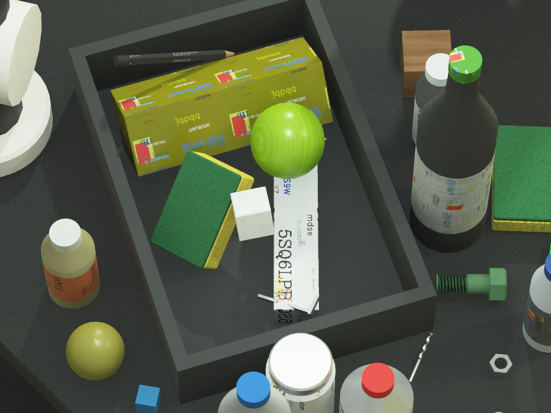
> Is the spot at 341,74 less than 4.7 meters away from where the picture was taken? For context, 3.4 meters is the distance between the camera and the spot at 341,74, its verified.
yes
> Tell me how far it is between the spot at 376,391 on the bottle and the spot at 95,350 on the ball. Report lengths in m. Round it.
0.4 meters
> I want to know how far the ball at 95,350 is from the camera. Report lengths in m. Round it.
It's 3.2 meters away.
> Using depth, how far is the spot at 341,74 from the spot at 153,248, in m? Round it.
0.4 meters
